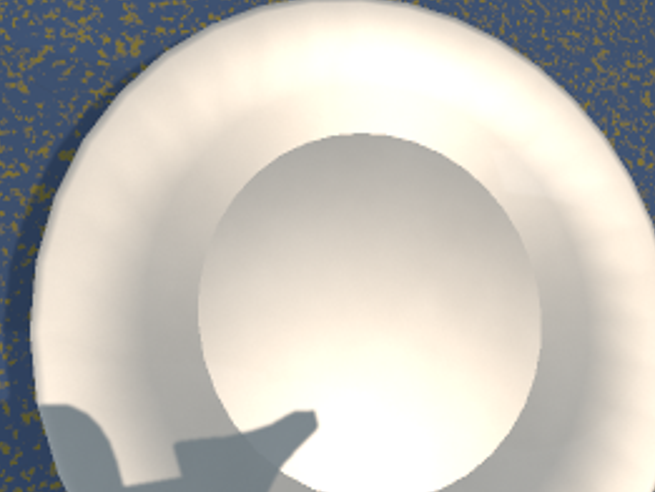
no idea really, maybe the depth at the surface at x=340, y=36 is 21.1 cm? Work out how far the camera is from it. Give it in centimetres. approximately 27.2 cm
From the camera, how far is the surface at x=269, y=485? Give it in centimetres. approximately 24.4 cm
